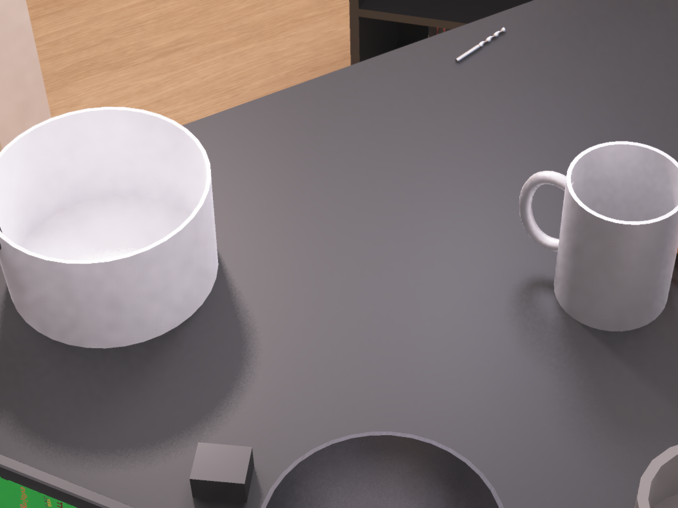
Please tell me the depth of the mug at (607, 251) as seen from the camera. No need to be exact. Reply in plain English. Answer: 105 cm, roughly.
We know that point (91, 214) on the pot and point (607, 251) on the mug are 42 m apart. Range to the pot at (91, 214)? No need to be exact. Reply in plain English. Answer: Depth: 120 cm.
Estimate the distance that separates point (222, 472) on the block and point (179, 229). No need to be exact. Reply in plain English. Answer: The distance is about 18 cm.
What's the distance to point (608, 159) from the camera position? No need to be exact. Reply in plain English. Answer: Approximately 110 cm.
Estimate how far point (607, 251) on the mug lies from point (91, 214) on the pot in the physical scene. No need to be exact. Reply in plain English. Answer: It looks closer to 42 cm, so I'd double-check that 42 m.
